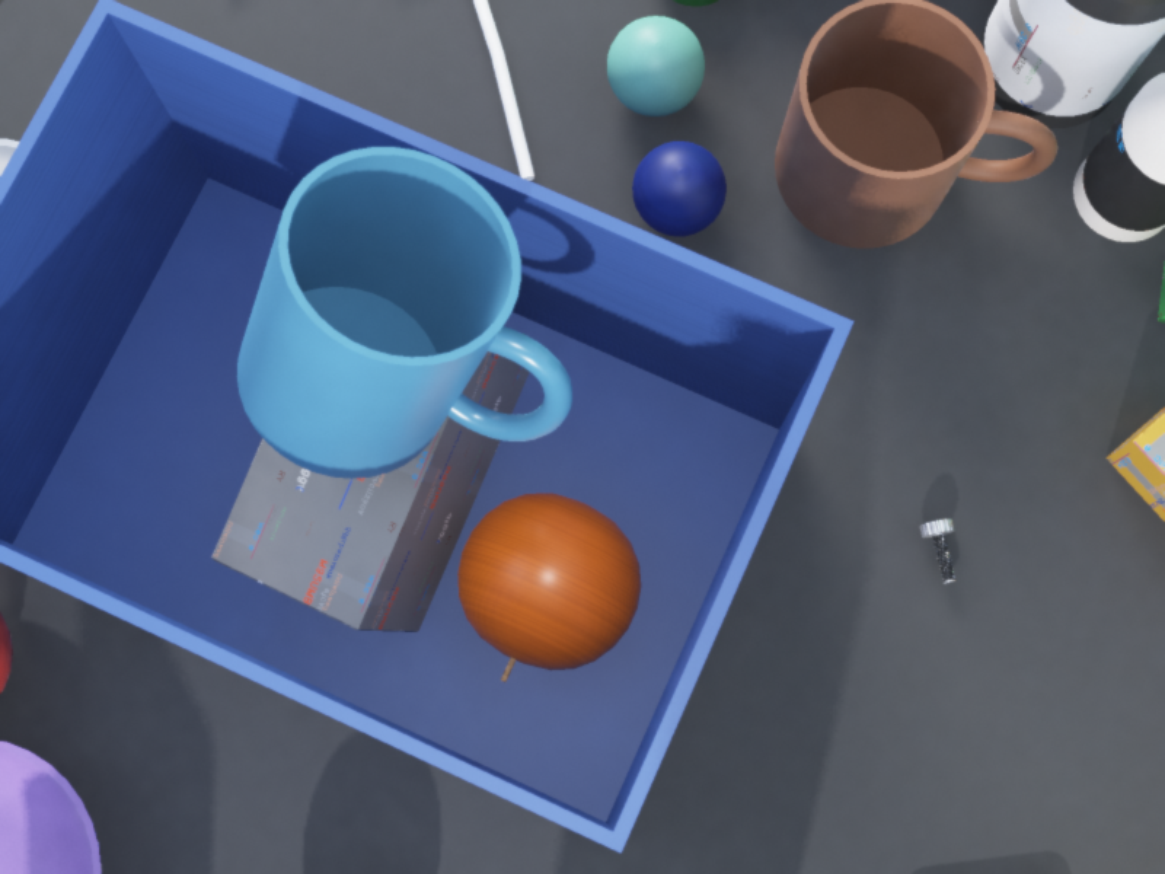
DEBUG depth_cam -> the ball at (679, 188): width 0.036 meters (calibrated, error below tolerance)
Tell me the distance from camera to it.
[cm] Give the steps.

Actual size ~ 3.6 cm (as stated)
Endpoints: (632, 189), (725, 189)
Apparent size = 725 - 632 = 93 px
Focal length ~ 1650 px
Distance from the camera = focal length * actual size / apparent size = 1650 * 3.6 / 93 = 63.9 cm
